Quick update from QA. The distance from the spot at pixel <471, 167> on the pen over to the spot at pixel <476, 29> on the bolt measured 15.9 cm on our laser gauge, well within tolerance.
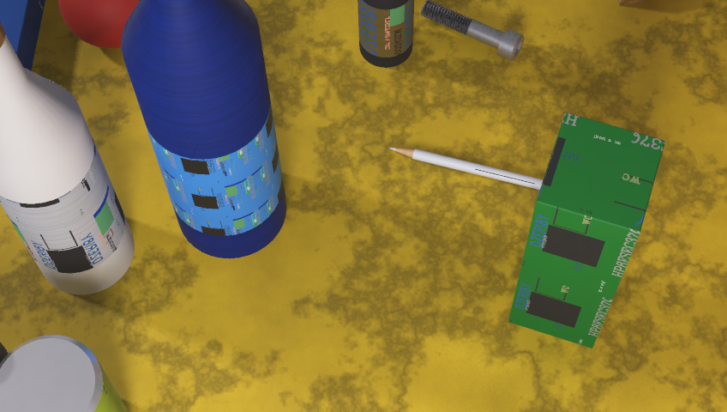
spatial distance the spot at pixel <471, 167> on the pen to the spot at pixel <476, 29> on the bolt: 15.9 cm
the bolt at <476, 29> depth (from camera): 125.6 cm
